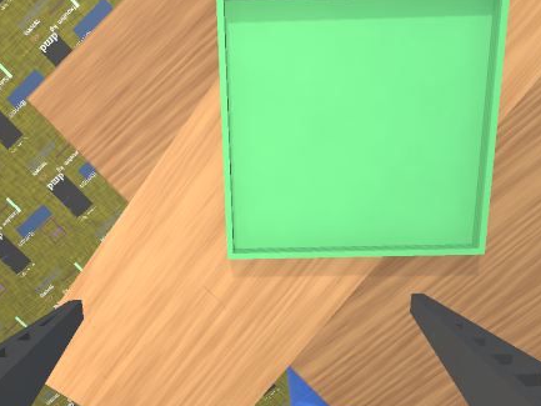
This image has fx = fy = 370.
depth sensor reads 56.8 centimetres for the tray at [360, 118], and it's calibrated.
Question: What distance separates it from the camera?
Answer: 56.8 centimetres.

